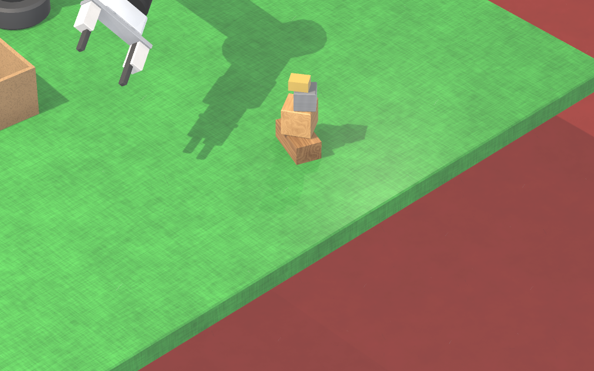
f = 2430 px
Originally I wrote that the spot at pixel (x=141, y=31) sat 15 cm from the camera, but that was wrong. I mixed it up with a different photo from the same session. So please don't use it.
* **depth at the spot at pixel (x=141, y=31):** 302 cm.
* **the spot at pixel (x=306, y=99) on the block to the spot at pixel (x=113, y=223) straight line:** 29 cm.
